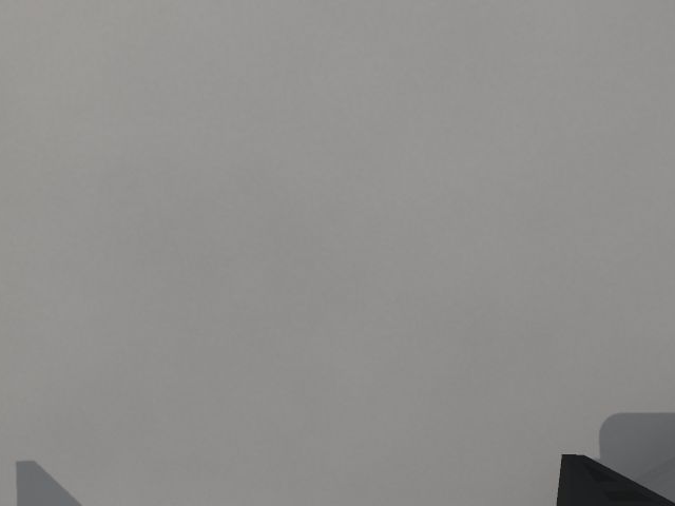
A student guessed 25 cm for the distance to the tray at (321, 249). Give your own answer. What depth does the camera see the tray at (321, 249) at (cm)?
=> ~13.5 centimetres
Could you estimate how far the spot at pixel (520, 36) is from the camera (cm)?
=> ~12.4 centimetres
